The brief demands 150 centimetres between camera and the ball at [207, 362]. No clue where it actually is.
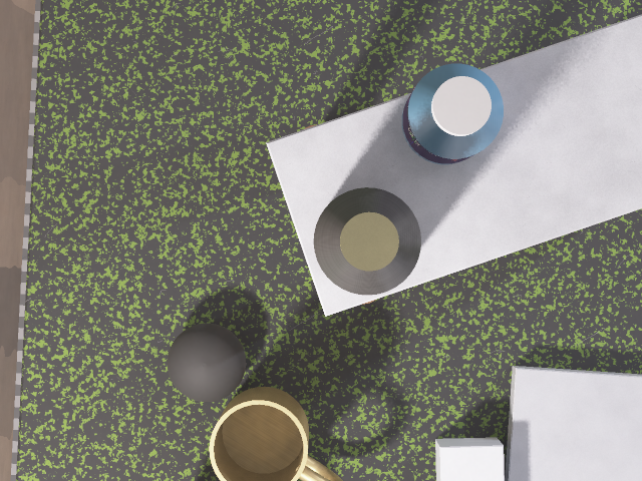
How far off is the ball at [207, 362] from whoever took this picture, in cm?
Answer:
130.7 cm
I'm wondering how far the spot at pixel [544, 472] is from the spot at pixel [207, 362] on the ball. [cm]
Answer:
25.7 cm
